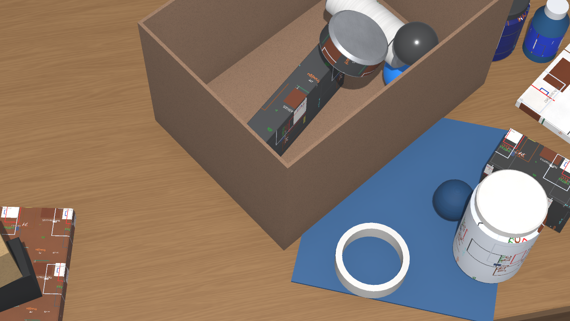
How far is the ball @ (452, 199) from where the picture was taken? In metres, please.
1.24
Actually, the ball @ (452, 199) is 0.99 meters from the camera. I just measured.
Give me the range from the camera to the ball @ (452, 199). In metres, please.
0.99
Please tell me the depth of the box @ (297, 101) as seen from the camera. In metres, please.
1.01
